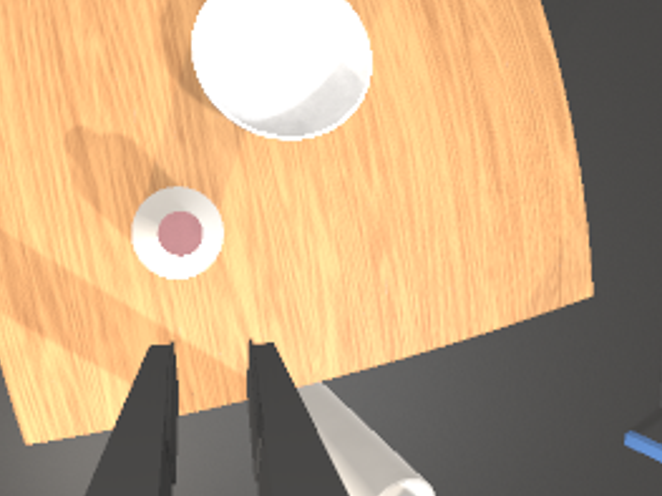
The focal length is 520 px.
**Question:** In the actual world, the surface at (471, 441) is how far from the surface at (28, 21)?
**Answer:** ~140 centimeters

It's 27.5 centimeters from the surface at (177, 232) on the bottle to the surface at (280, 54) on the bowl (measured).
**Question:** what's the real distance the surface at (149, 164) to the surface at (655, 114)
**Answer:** ~188 centimeters

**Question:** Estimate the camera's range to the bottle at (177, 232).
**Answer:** ~34 centimeters

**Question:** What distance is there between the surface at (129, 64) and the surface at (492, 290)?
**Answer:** ~49.3 centimeters

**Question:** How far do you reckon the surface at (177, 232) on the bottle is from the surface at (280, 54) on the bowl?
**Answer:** 27.5 centimeters

